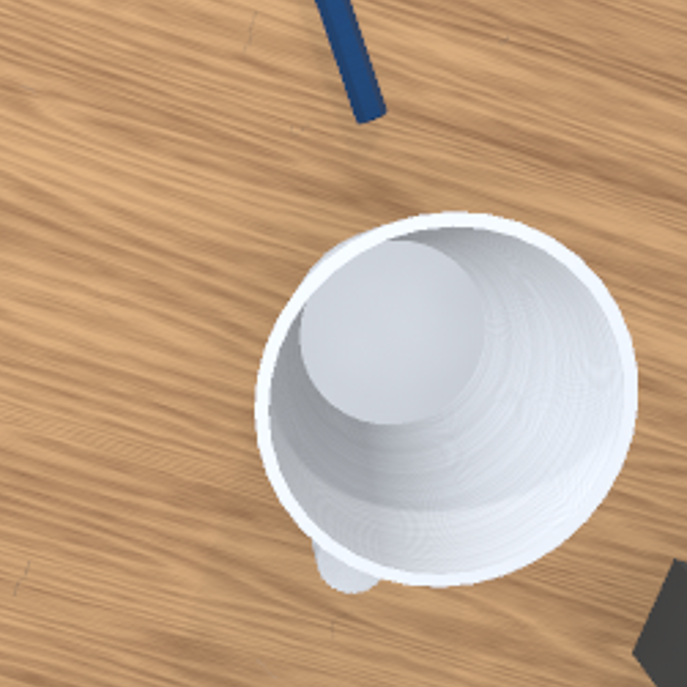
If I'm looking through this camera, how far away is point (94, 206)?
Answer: 36.9 cm, roughly.
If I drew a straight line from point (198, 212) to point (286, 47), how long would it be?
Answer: Roughly 4.9 cm.
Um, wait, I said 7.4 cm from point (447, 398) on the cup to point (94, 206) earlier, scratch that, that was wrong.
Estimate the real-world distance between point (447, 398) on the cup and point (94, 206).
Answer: 11.3 cm
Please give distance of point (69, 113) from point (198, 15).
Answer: Approximately 4.3 cm.
